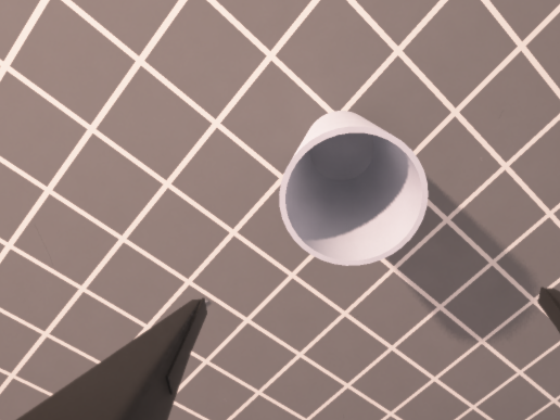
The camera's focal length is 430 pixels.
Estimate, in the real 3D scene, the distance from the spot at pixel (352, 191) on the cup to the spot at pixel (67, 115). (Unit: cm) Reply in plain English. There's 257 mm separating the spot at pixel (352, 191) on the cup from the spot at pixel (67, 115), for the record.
The straight-line distance between the spot at pixel (352, 191) on the cup and the spot at pixel (67, 115) is 25.7 cm.

